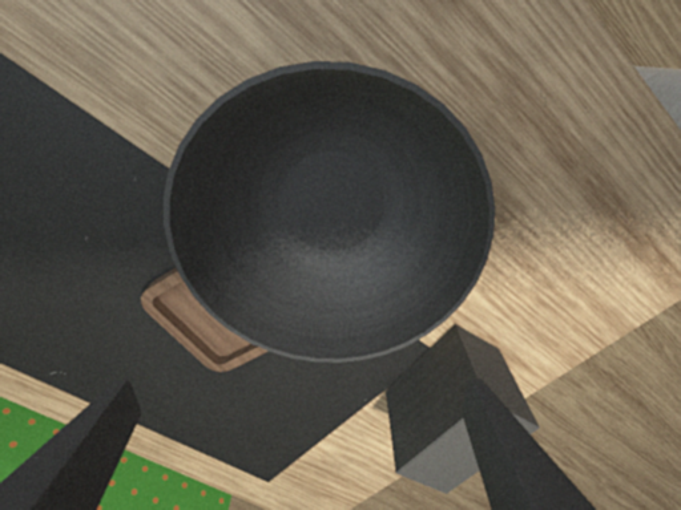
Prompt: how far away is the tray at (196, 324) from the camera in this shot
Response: 305 millimetres

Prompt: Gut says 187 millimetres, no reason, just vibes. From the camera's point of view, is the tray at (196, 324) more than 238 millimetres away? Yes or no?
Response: Yes

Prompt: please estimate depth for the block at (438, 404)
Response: 276 millimetres

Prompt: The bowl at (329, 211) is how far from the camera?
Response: 255 millimetres

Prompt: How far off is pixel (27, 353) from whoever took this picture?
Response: 325 millimetres

